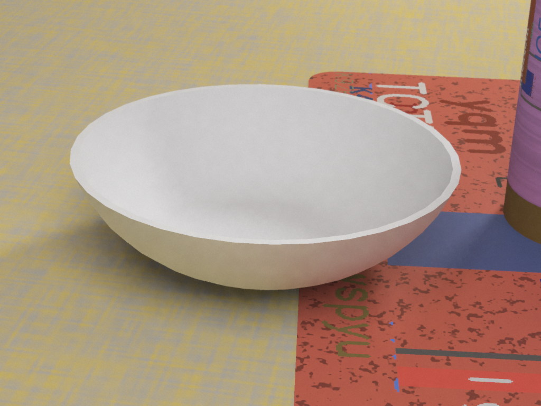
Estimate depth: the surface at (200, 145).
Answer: about 48.7 cm
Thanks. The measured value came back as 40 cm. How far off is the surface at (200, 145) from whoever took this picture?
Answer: 40 cm
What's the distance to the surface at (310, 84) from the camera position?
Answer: about 49.9 cm
